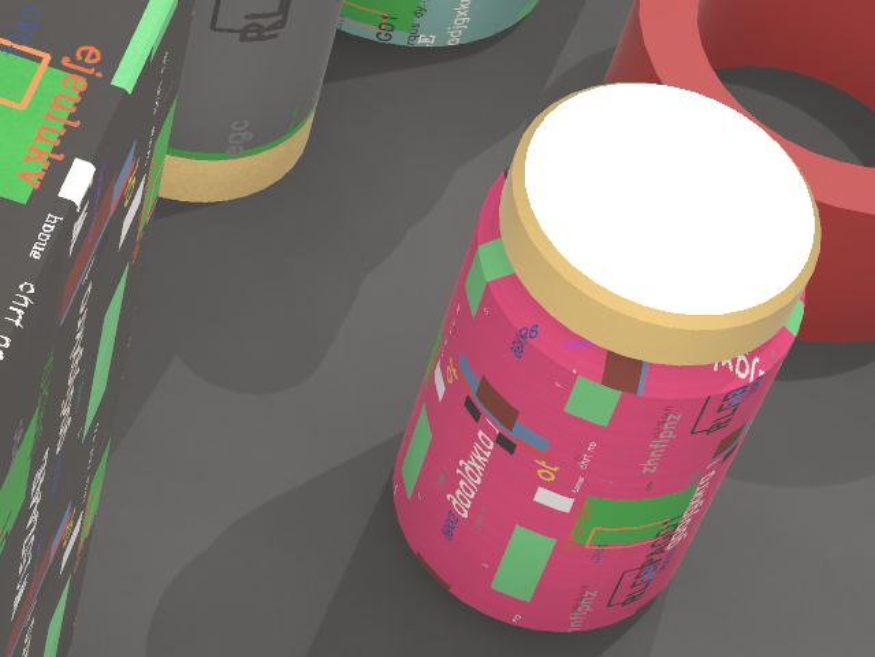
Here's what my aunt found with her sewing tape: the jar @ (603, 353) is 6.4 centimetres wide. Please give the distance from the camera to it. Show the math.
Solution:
Real size = 6.4 cm (your figure)
Endpoints: (456, 285), (747, 430)
Size in pixels = sqrt((747 - 456)^2 + (430 - 285)^2) = 325 px
Focal length: about 2640 px
Depth = focal length * real size / size in pixels = 2640 * 6.4 / 325 = 52.0 cm
